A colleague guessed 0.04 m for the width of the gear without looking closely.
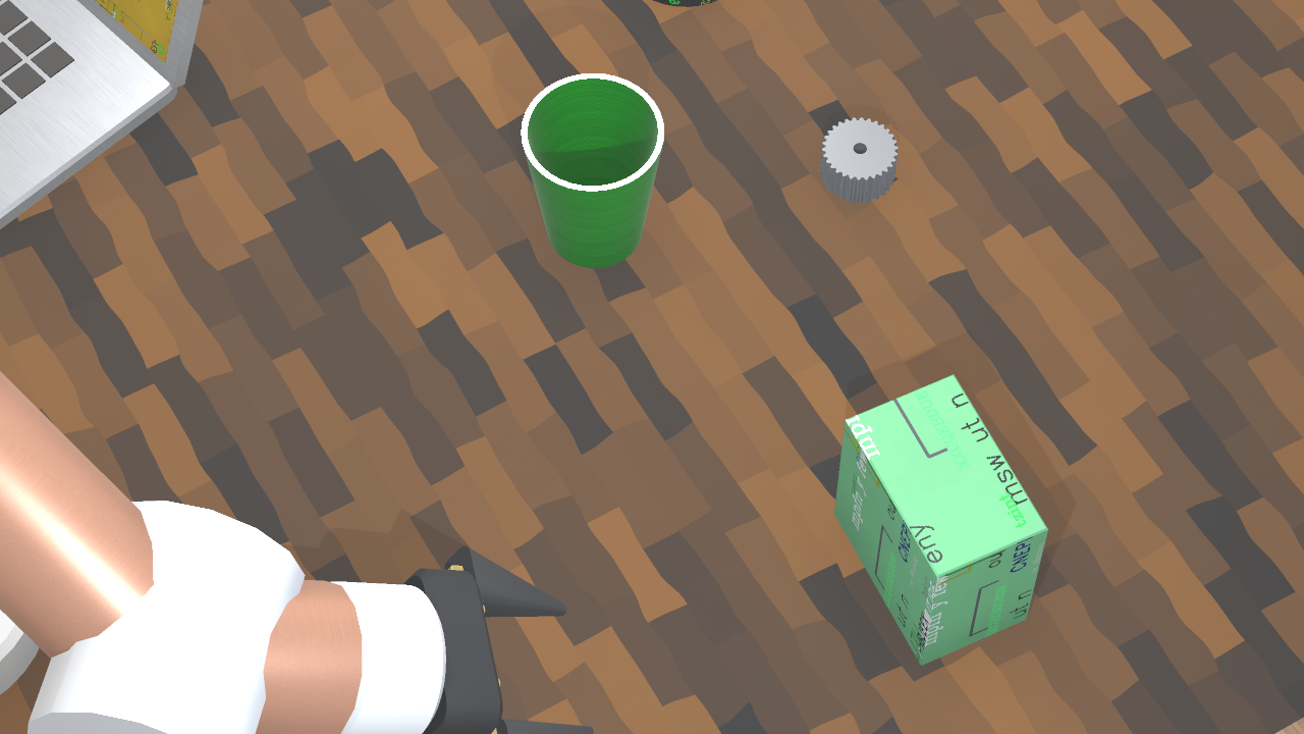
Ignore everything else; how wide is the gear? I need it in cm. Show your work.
Depth ≈ 155.5 cm
Opposite edges: (821, 156), (896, 164)
Apparent size = √((896 - 821)² + (164 - 156)²) = 75 px
Focal length ≈ 3090 px
True size = depth × apparent size / focal length = 155.5 × 75 / 3090 = 3.8 cm
